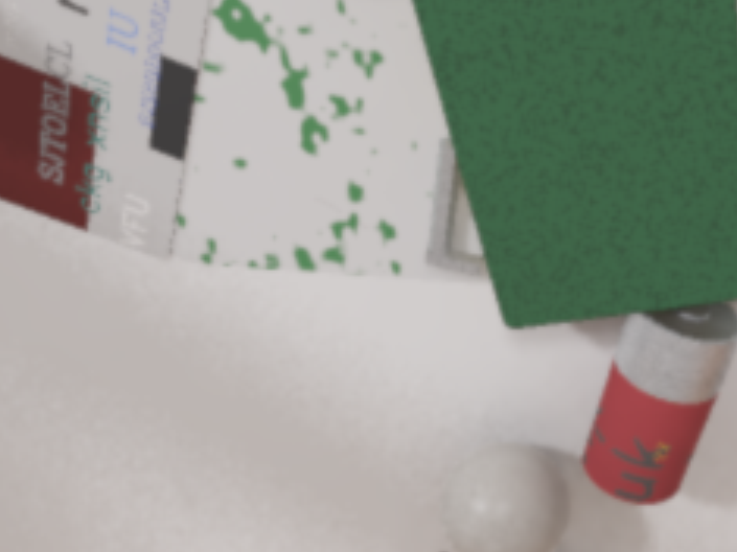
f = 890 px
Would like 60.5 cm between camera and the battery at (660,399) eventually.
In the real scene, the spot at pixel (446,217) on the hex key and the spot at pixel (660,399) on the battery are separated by 7.9 cm, point to point.
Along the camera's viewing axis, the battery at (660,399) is 23.3 cm out.
